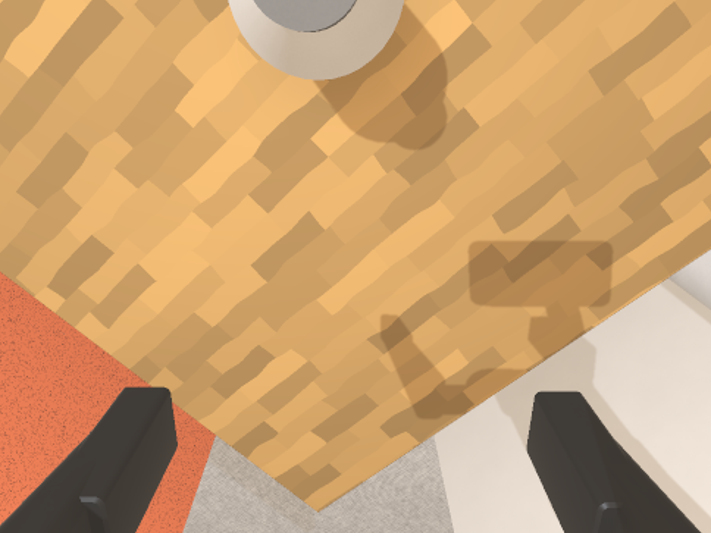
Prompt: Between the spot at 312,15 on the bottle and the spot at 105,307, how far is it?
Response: approx. 28.2 cm

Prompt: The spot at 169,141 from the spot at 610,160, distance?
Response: approx. 26.4 cm

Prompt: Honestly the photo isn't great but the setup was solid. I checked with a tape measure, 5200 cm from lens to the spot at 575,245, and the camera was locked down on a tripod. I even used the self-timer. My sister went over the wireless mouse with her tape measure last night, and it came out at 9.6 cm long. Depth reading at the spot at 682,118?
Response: approx. 29.3 cm

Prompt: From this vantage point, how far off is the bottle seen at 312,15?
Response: approx. 12.6 cm

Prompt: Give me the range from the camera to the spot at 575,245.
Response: It looks closer to 32.5 cm, so I'd double-check that 5200 cm.

